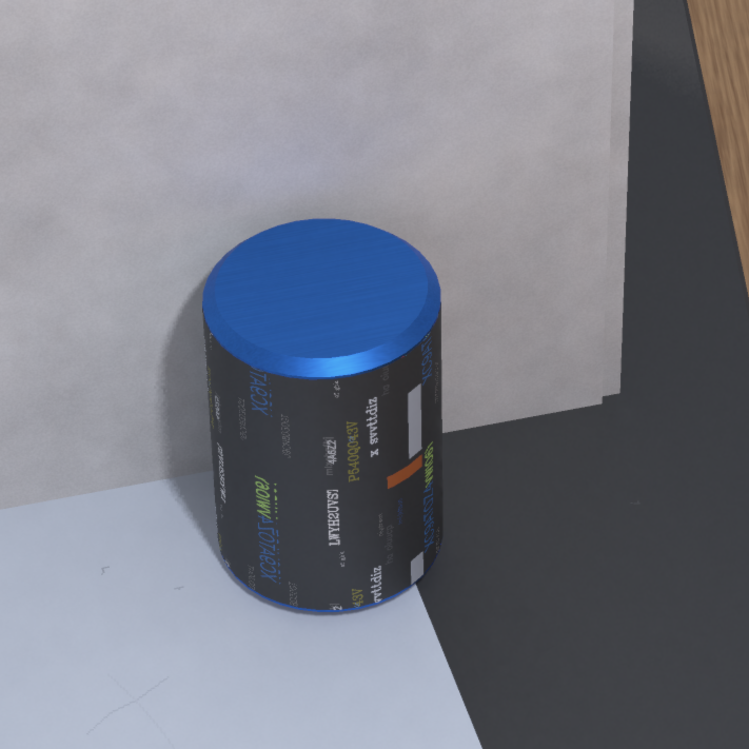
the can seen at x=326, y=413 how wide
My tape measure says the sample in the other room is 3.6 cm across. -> approximately 7.3 cm
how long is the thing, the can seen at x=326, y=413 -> approximately 12.6 cm
